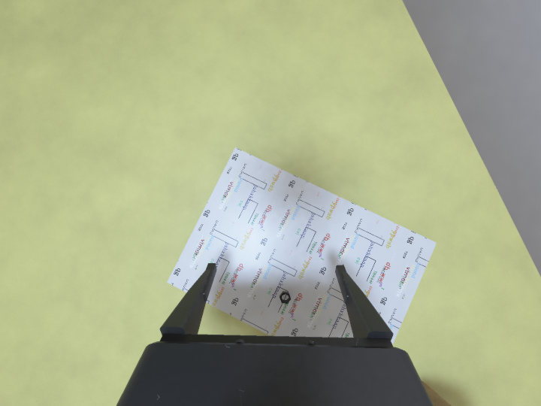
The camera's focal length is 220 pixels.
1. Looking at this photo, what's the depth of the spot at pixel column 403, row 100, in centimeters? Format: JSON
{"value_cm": 24.5}
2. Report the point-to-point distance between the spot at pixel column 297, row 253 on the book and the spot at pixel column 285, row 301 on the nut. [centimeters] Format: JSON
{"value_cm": 4.6}
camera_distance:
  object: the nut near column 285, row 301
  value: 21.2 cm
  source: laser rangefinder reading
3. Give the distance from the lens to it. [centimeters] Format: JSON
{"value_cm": 21.2}
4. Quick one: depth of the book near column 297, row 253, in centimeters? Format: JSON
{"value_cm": 21.8}
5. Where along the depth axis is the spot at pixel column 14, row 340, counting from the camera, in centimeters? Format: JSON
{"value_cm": 23.3}
